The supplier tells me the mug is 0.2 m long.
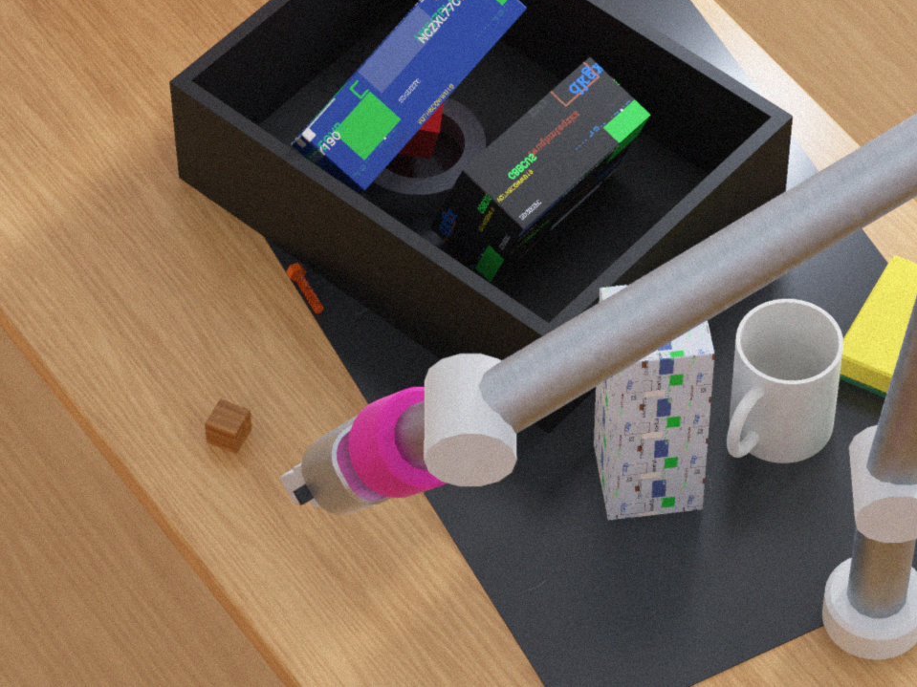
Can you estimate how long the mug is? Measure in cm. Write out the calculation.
True span = 20.0 cm (your figure)
There's nothing to calculate: the length is 20.0 cm.
